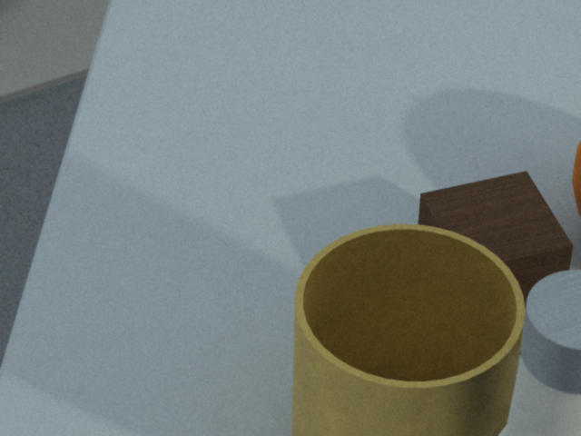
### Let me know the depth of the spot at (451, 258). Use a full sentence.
In camera coordinates, the spot at (451, 258) has a depth of 77.1 cm.

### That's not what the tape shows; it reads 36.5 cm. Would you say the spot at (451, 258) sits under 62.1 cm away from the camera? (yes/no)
yes

